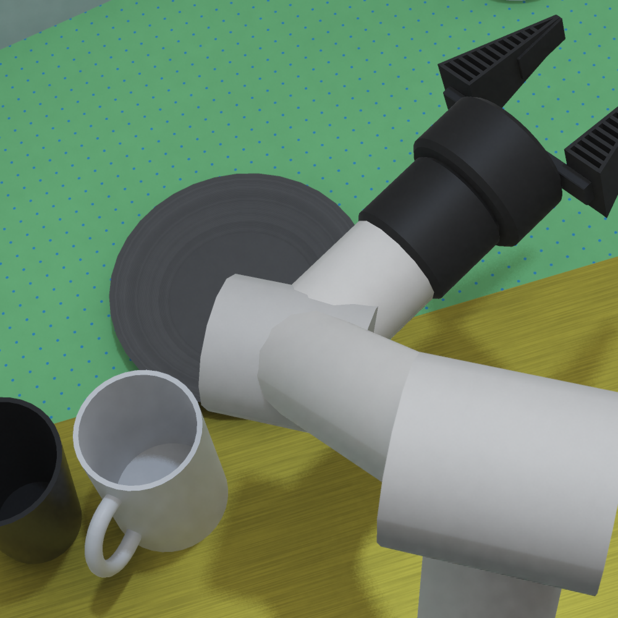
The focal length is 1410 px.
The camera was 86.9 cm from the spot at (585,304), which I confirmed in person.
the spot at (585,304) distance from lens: 86.9 cm
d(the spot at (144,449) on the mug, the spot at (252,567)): 9.8 cm
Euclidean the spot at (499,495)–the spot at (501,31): 60.9 cm
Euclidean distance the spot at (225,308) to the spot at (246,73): 38.6 cm
